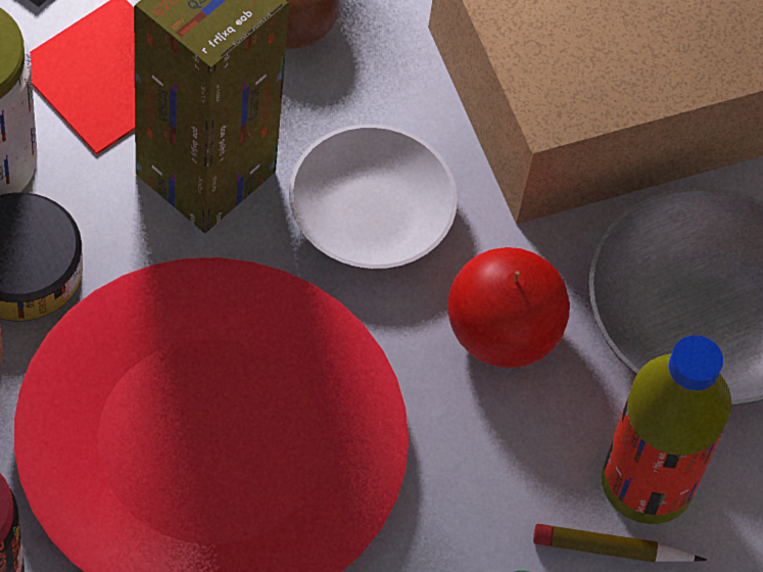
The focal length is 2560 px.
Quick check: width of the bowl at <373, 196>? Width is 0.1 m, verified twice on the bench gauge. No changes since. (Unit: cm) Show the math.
Physical span = 10.0 cm (from the question)
No estimate is needed, so the answer is 10.0 cm.
